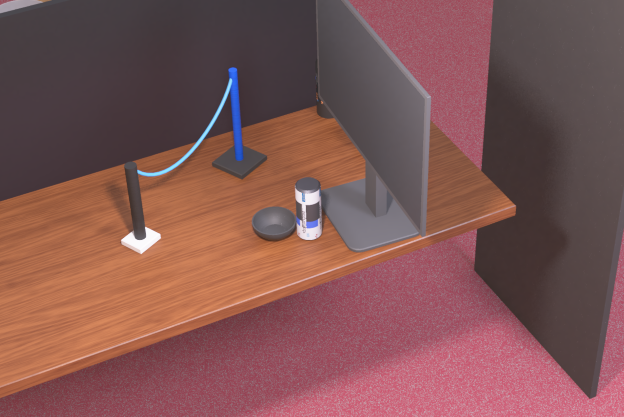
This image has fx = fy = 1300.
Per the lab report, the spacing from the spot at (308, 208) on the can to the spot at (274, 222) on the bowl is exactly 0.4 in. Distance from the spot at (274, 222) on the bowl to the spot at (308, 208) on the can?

Roughly 0.4 feet. The 0.4 in figure must have the wrong number or unit.

